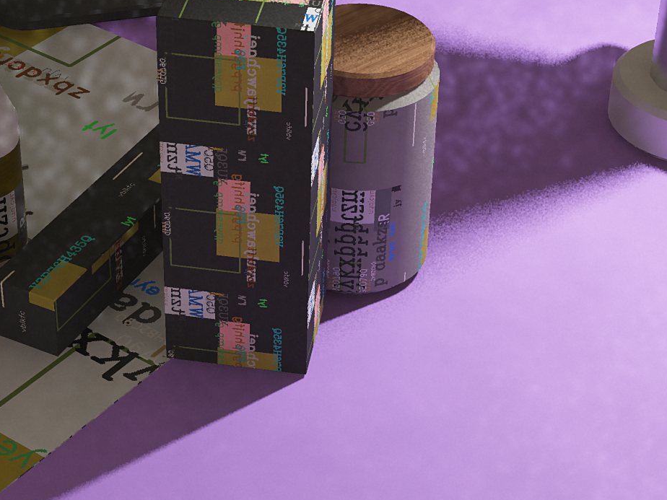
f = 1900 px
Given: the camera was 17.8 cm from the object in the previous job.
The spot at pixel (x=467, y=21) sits 132.3 cm from the camera.
